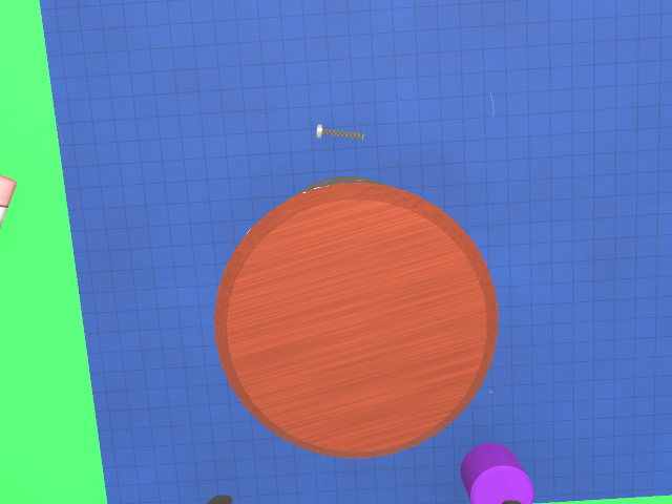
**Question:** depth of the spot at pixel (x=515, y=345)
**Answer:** about 25.9 centimetres

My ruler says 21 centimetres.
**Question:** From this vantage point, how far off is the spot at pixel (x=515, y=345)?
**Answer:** 21 centimetres

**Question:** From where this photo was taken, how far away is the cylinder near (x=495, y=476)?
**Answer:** about 19.8 centimetres

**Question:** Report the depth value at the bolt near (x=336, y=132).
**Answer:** about 19.6 centimetres

